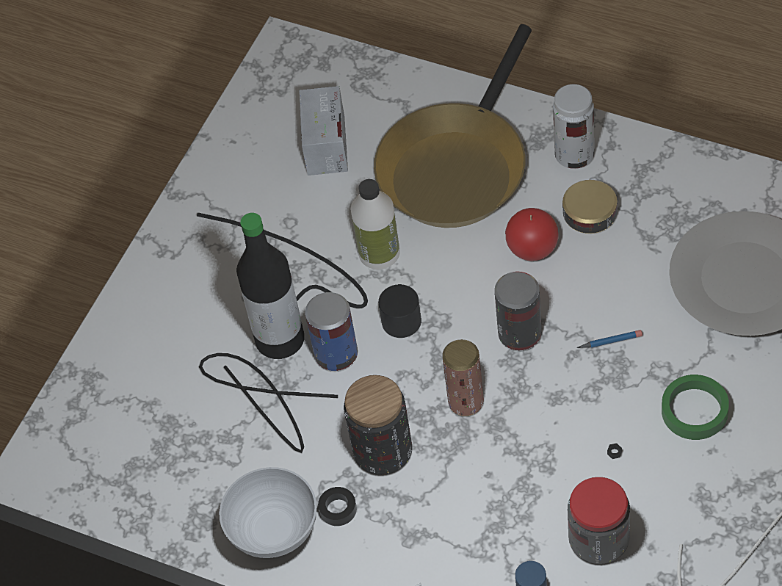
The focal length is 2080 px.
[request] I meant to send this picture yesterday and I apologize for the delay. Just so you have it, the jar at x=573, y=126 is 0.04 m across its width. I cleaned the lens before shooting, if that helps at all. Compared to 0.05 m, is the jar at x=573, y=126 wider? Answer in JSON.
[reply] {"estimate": false}
